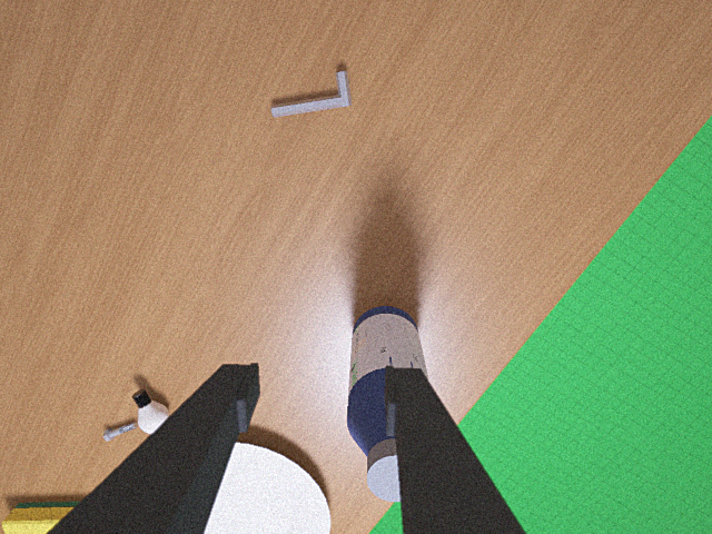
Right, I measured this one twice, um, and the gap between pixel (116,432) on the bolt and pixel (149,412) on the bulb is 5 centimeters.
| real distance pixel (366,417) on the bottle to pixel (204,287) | 18 centimeters. |
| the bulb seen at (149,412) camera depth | 39 centimeters. |
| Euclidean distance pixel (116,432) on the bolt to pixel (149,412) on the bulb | 5 centimeters. |
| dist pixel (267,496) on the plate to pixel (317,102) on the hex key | 34 centimeters. |
